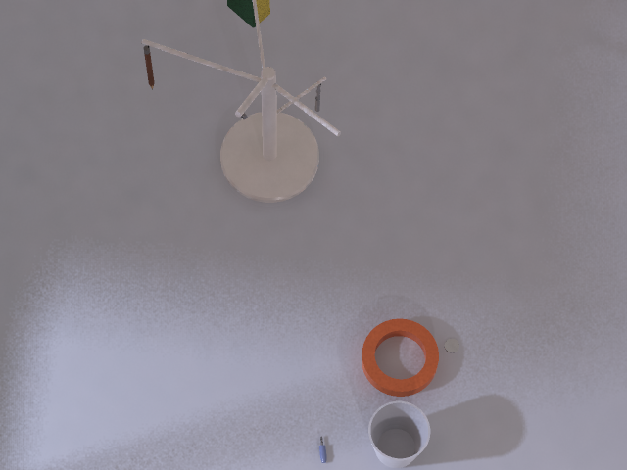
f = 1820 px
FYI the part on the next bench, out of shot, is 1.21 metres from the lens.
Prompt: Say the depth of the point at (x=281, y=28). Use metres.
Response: 2.92 metres

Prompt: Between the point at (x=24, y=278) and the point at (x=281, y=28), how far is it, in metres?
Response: 0.58 metres

